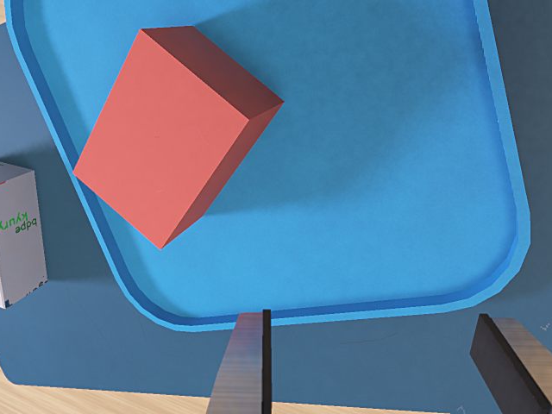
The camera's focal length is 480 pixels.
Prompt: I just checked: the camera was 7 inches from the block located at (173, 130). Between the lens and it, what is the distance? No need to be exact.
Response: 7 inches

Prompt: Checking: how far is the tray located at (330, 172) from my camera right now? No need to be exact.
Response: 8 inches

